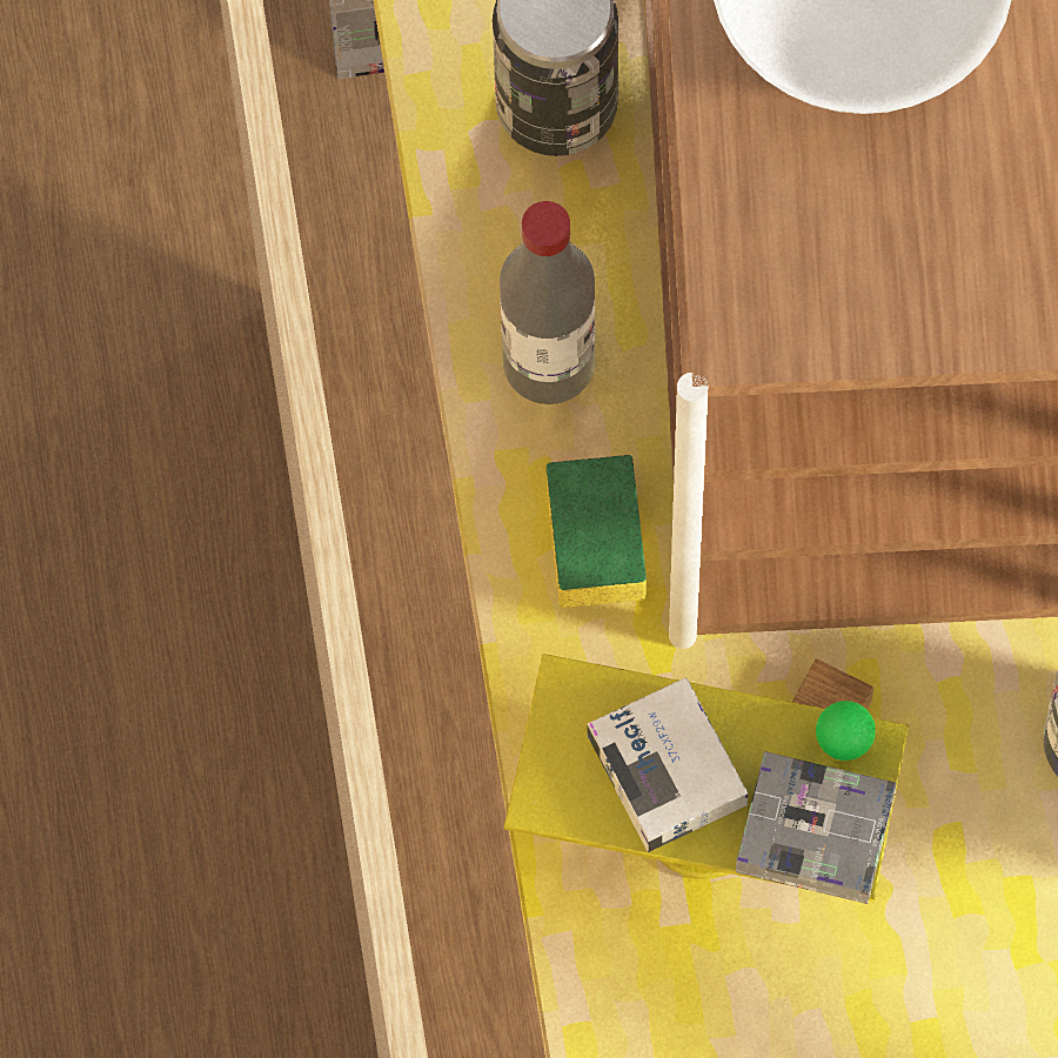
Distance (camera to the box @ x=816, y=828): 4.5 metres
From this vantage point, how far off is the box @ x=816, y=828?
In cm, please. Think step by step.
Distance from the camera = 450.0 cm (your figure)
No estimate is needed, so the answer is 450.0 cm.
